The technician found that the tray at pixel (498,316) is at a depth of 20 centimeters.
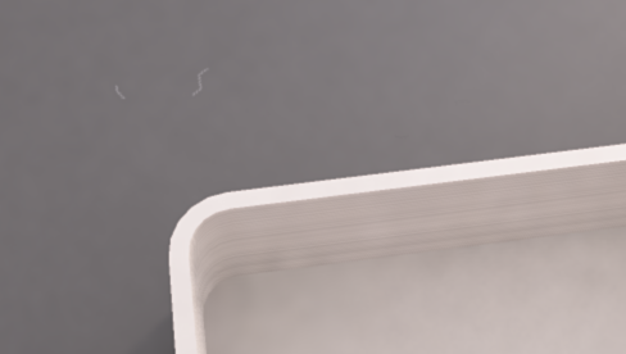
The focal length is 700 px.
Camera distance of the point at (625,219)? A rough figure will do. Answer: 21 centimeters.
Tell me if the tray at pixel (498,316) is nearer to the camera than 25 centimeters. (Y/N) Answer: Y.
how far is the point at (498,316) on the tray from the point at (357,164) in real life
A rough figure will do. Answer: 6 centimeters.
